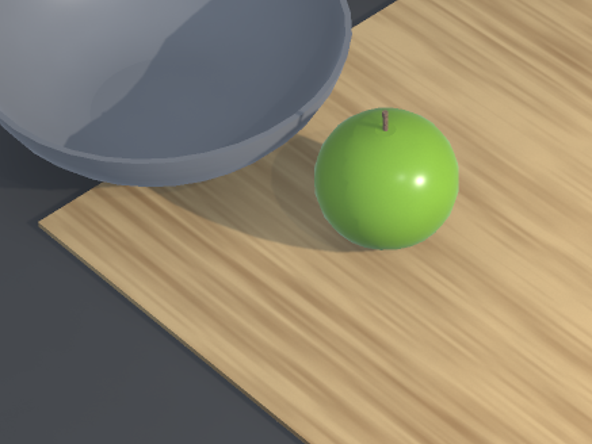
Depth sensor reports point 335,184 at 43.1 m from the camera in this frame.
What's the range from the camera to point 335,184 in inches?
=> That 43.1 m doesn't fit this picture. I'd estimate 43.1 inches.
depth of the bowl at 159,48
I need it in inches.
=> 48.2 inches
